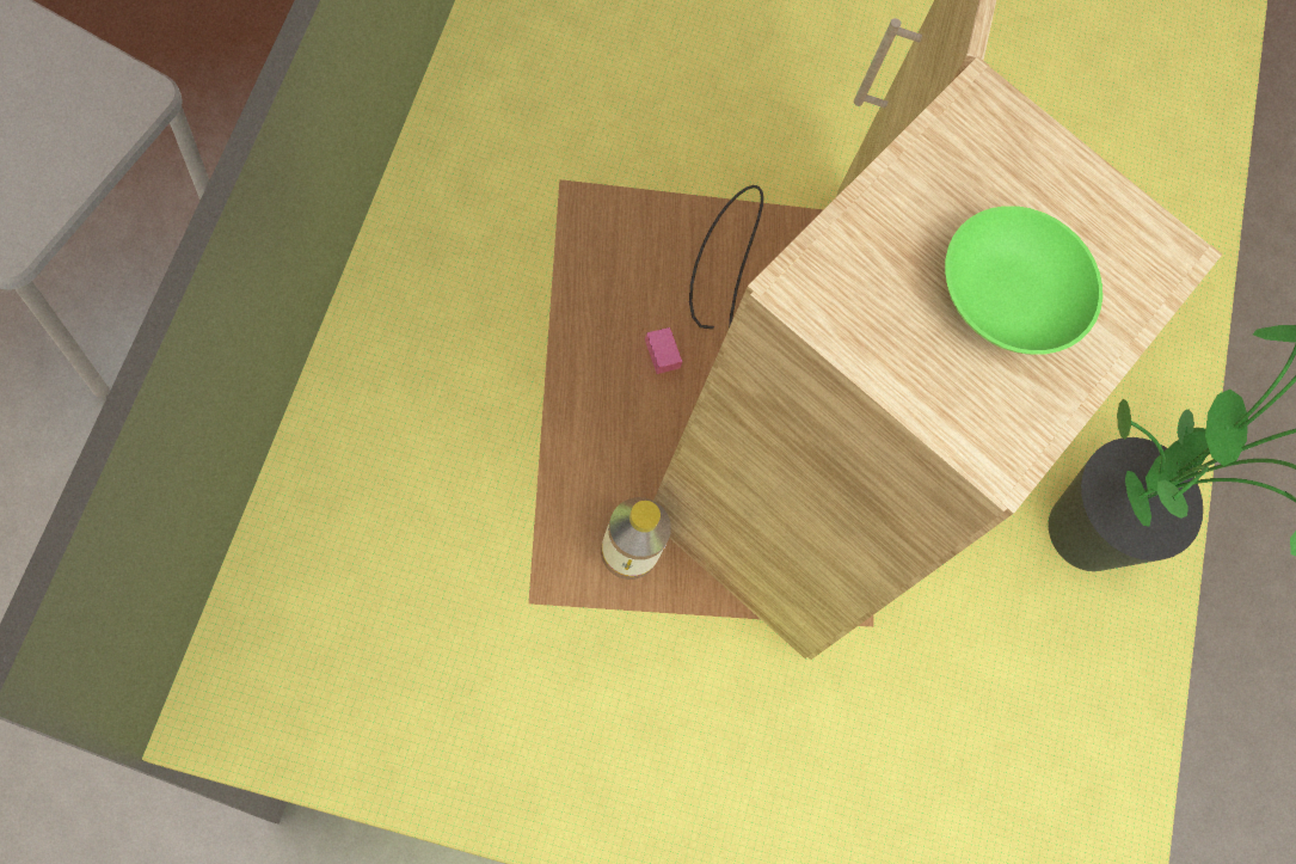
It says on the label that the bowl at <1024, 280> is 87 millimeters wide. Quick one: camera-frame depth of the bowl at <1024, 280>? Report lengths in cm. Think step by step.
True size ≈ 8.7 cm, as given
Edge pixels: (949, 243), (1097, 317)
Size in the image = √((1097 − 949)² + (317 − 243)²) = 165 px
Focal length ≈ 1220 px
Depth = focal length × true size ÷ size in the image = 1220 × 8.7 ÷ 165 = 64.3 cm
